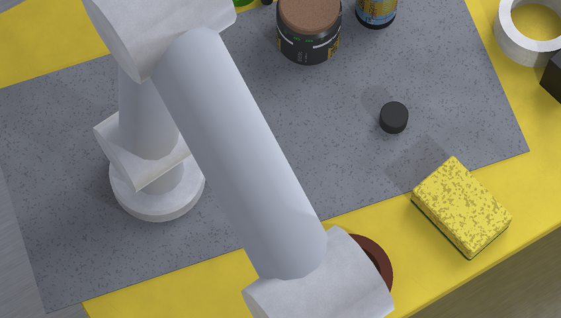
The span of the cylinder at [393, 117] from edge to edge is 3 centimetres.
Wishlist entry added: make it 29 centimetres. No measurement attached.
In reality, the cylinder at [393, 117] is 3 centimetres wide.
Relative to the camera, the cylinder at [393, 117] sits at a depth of 184 centimetres.
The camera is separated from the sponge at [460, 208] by 178 centimetres.
